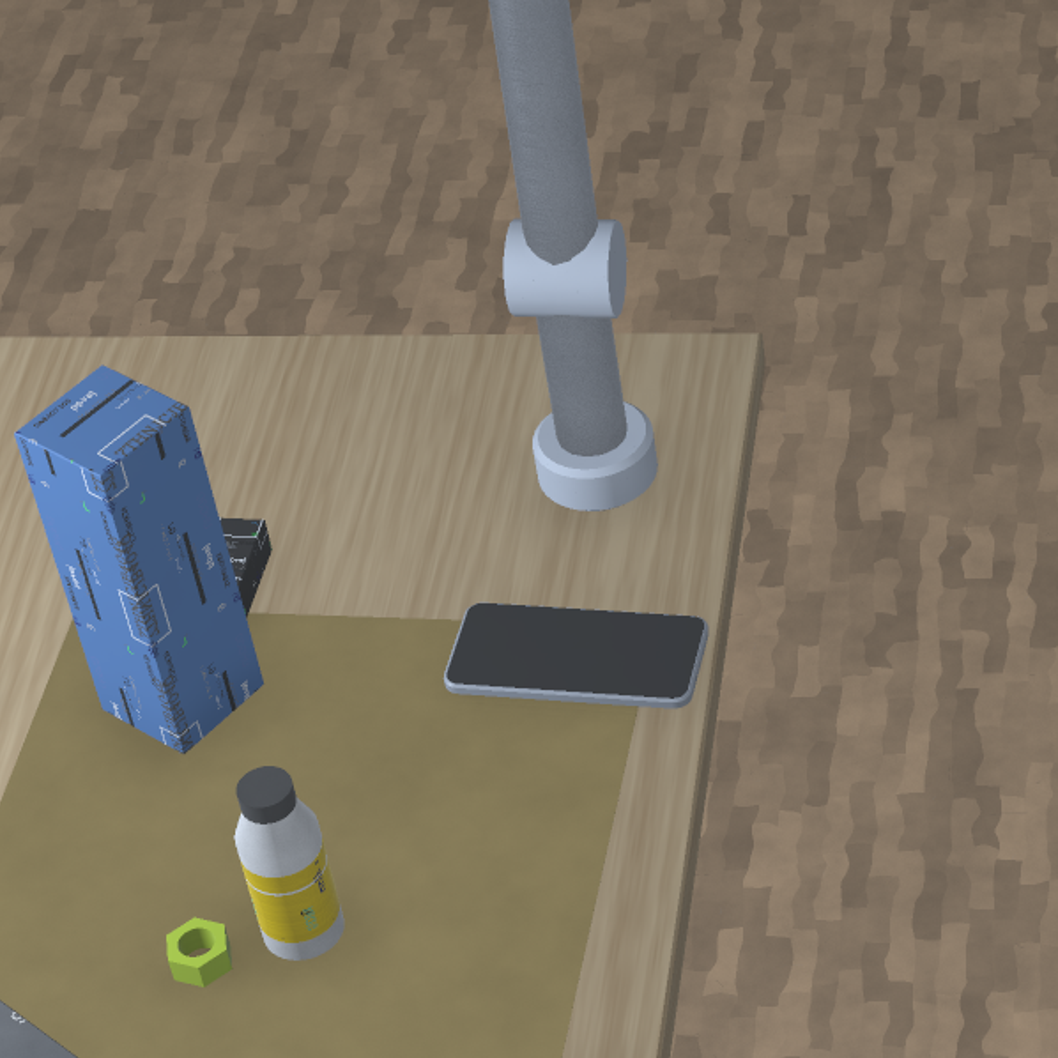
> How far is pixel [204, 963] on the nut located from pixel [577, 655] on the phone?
0.3 metres
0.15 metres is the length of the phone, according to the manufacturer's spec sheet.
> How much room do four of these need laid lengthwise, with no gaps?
0.6 metres
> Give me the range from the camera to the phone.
1.97 metres
